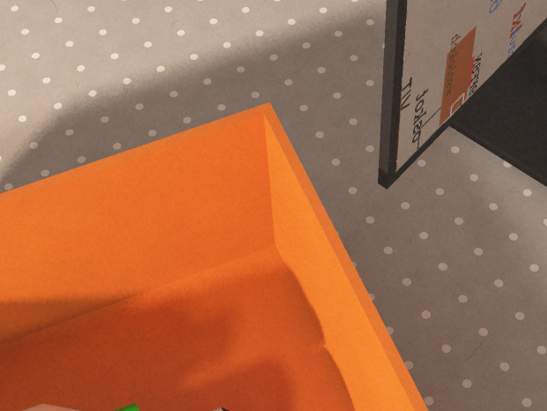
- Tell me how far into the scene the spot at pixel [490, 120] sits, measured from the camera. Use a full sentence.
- Relative to the camera, the spot at pixel [490, 120] sits at a depth of 973 mm.
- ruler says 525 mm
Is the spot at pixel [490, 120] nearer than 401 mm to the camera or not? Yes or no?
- No
